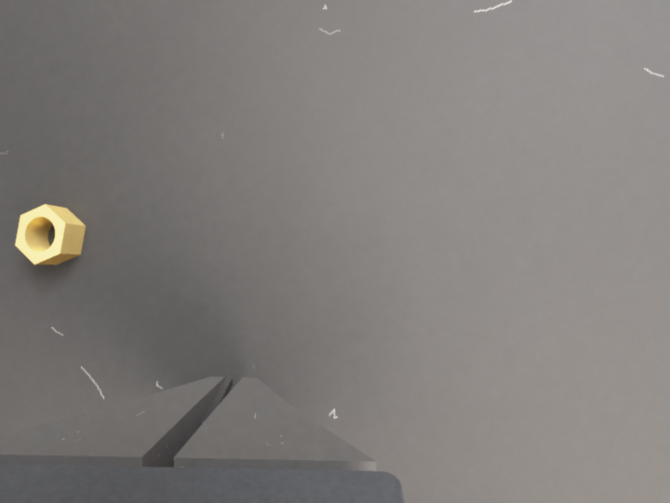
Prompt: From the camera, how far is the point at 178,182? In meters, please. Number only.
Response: 0.133

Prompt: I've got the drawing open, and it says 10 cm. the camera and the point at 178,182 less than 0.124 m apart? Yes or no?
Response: Yes

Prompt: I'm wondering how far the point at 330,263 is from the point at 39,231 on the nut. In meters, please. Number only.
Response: 0.071

